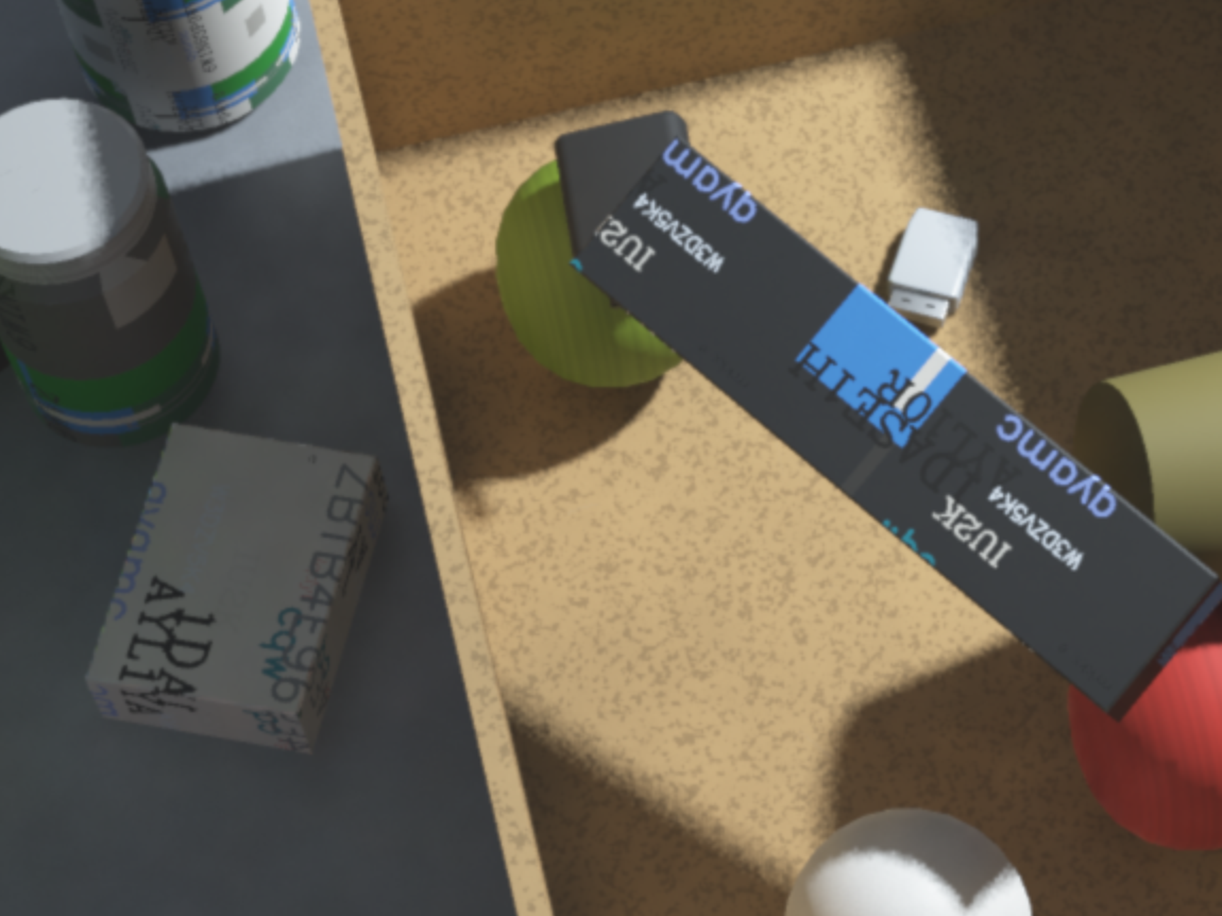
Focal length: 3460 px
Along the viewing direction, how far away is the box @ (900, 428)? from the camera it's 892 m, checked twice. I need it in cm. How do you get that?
892 m can't be right, so I'll go by the picture.
Actual size ~ 4.4 cm
Edges: (844, 492), (953, 362)
Size in pixels = sqrt((953 - 844)**2 + (492 - 362)**2) = 170 px
Distance = focal length * actual size / size in pixels = 3460 * 4.4 / 170 = 89.6 cm
